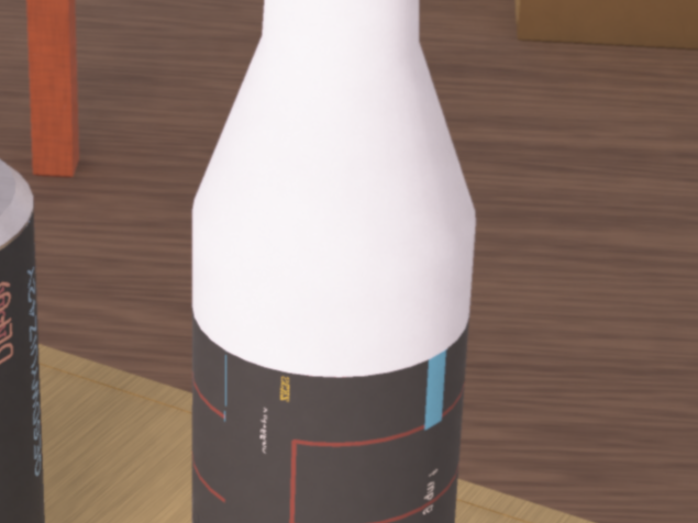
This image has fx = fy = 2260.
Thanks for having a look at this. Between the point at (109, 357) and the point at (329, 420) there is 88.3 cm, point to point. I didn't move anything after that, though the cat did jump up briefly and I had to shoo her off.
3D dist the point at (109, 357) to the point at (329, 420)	88.3 cm
